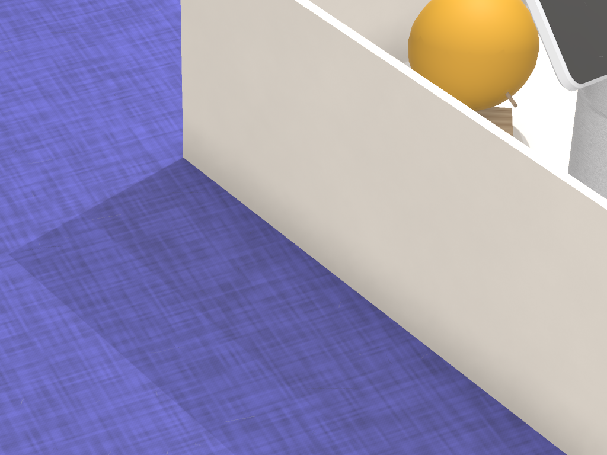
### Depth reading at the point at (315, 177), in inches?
49 in.

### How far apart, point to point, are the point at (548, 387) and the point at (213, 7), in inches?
12 in.

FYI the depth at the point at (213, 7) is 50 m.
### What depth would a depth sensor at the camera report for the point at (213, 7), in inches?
50 m can't be right. It looks like about 50 in.

